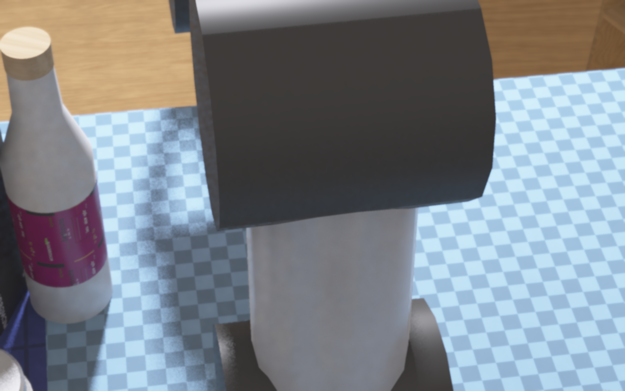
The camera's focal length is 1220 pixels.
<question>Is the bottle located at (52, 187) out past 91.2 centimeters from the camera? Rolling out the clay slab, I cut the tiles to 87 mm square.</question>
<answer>no</answer>
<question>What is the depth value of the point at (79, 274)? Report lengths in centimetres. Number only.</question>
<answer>83.9</answer>
